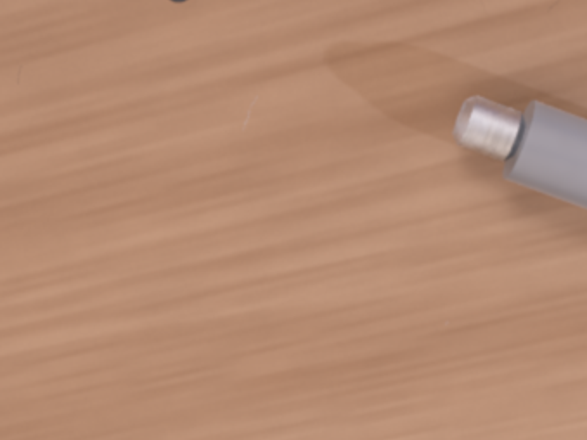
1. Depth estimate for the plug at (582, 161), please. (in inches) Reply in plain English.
The camera sees the plug at (582, 161) at a depth of 7.6 inches.
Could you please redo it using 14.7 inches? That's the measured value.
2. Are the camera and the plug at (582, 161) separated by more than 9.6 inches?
yes
